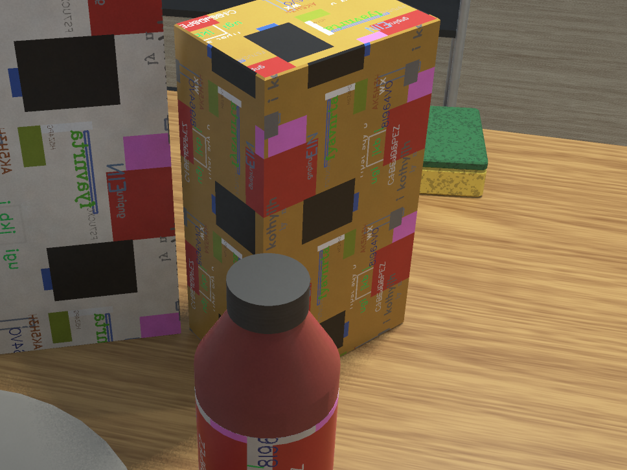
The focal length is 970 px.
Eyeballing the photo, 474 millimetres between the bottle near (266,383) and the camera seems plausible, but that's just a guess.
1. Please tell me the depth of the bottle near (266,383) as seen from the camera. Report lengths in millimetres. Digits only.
344
